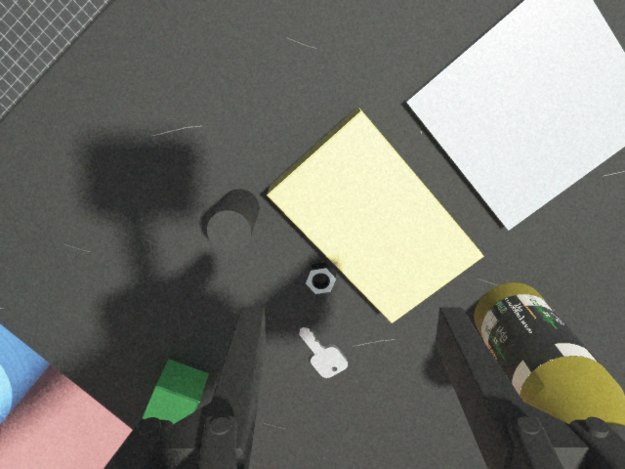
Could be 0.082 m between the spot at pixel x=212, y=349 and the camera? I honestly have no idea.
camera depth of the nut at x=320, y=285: 0.292 m
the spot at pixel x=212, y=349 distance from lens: 0.315 m
